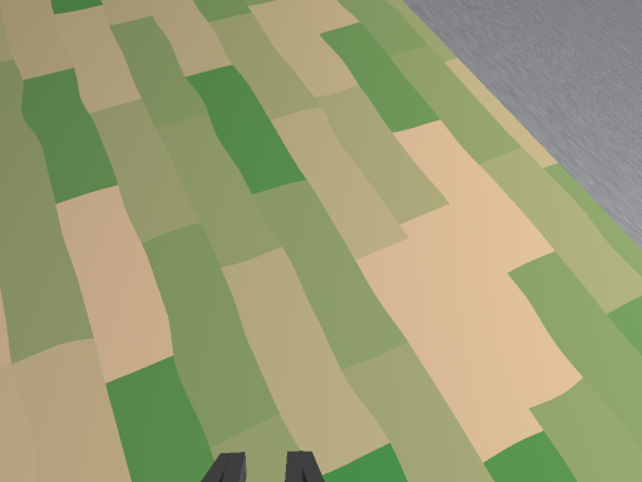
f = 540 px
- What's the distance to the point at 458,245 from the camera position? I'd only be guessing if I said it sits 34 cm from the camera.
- Its depth is about 27.2 cm.
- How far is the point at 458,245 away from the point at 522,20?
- It's about 178.4 cm.
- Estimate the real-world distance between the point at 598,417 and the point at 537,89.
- Approximately 155.5 cm.
